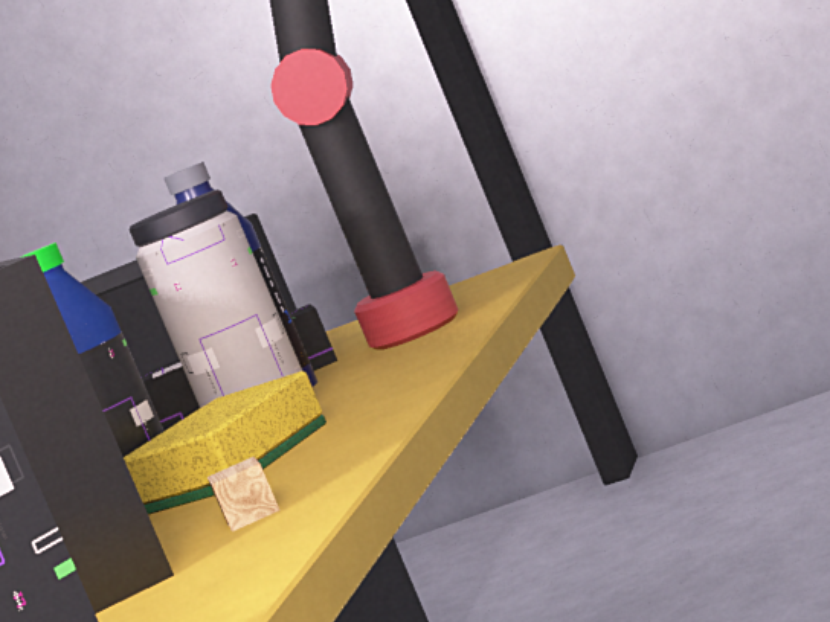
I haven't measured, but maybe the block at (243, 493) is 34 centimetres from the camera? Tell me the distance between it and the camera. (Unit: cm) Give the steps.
Real size: about 2.6 cm
Edges: (220, 504), (267, 483)
Apparent size = sqrt((267 - 220)^2 + (504 - 483)^2) = 51 px
Focal length: about 2020 px
Depth = focal length * real size / apparent size = 2020 * 2.6 / 51 = 103.0 cm
